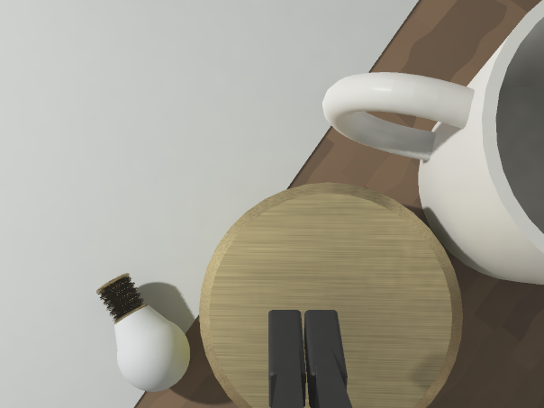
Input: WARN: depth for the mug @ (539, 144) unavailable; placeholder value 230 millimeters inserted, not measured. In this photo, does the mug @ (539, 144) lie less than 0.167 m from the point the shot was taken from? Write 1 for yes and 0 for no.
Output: 0
